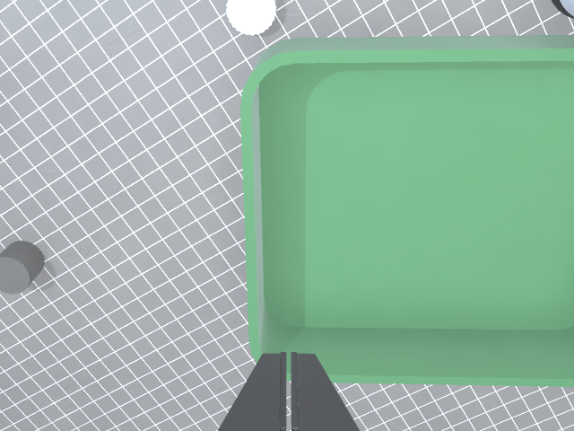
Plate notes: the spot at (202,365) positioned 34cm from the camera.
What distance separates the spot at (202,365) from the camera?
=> 34cm
